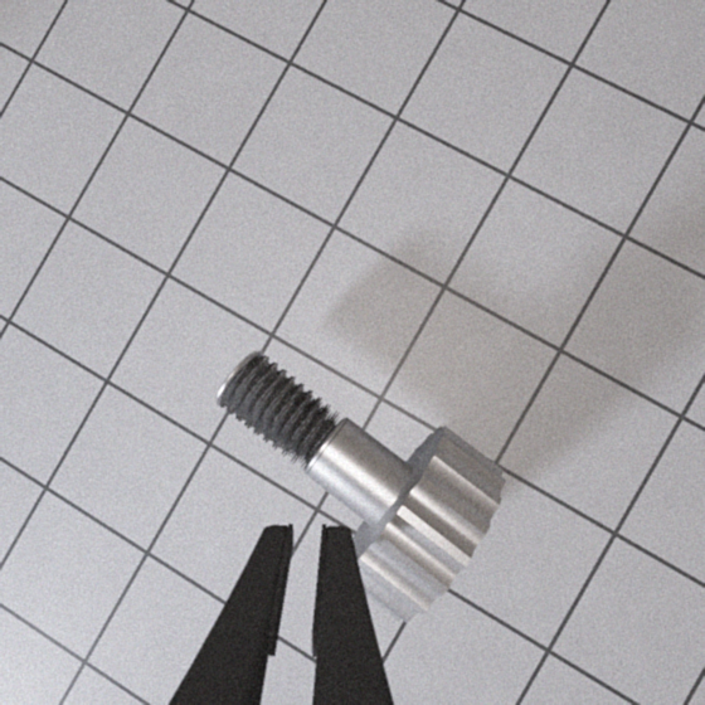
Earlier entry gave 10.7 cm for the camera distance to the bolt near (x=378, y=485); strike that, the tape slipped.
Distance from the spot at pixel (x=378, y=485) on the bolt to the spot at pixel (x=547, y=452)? 6.2 cm
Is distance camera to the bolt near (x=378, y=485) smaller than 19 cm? Yes
